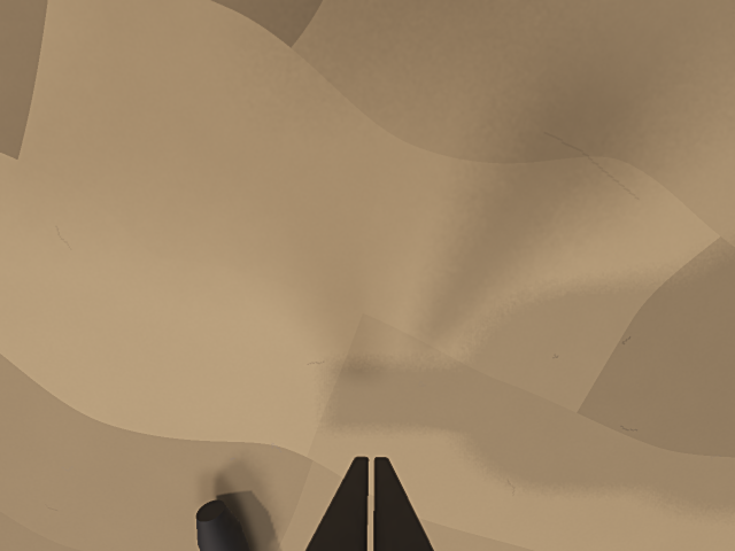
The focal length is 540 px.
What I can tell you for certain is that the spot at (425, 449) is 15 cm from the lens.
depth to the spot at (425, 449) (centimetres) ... 15
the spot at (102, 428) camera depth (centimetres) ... 14.7
